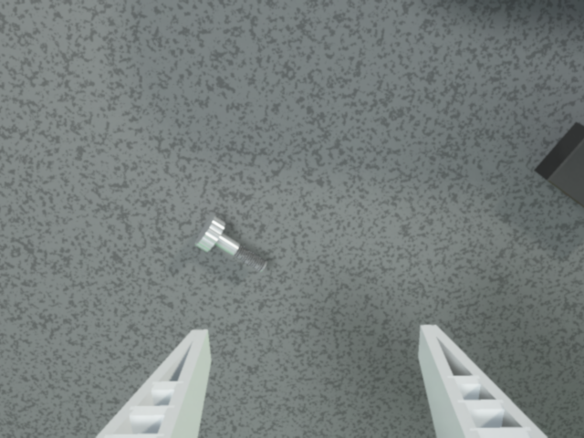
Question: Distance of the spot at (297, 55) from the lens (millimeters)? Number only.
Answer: 185

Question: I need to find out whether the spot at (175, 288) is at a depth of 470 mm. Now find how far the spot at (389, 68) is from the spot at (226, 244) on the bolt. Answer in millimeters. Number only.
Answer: 80

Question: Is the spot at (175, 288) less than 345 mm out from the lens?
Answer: Yes

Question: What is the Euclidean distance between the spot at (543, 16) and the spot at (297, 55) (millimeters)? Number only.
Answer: 79

